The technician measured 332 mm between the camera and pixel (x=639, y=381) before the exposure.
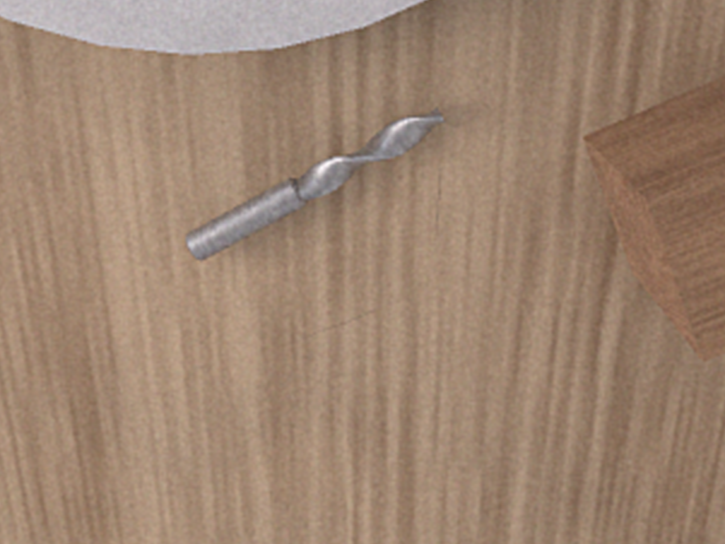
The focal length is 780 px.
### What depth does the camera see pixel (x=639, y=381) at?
332 mm

